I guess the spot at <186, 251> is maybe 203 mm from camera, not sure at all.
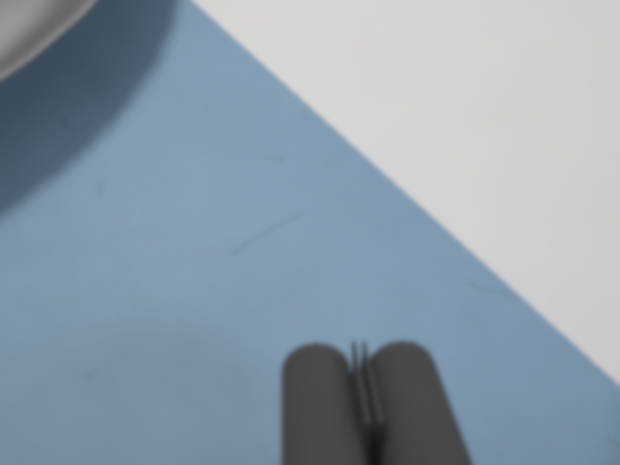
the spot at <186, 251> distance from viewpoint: 153 mm
